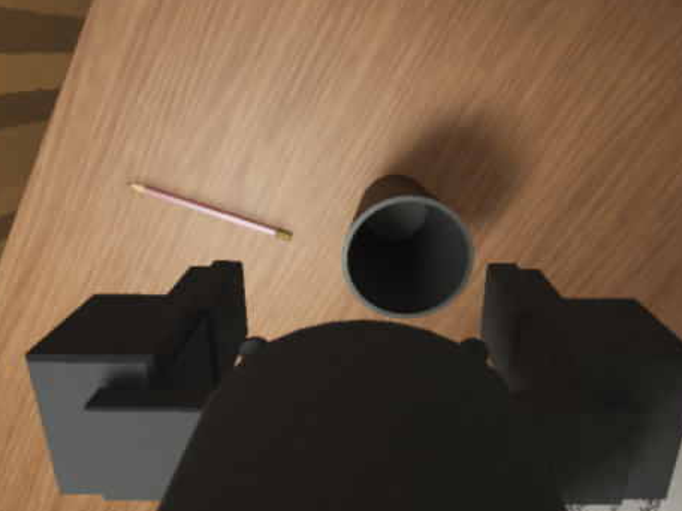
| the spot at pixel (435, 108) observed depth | 13 in |
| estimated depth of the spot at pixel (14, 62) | 30 in |
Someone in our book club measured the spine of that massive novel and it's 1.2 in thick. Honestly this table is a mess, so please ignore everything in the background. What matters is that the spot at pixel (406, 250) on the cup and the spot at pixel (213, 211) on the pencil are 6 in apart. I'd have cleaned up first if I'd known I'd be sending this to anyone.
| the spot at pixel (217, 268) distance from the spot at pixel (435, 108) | 11 in |
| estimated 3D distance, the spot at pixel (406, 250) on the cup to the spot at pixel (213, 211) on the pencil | 6 in |
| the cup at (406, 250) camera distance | 15 in |
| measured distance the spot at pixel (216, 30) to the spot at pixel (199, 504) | 14 in |
